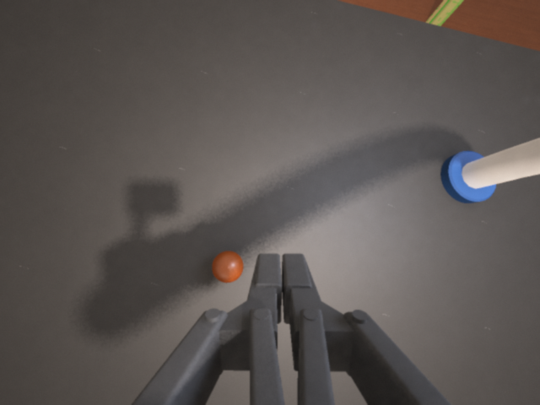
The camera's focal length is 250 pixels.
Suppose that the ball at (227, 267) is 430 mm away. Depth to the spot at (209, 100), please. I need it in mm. 544 mm
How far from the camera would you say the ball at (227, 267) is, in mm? 430 mm
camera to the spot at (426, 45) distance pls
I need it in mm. 646 mm
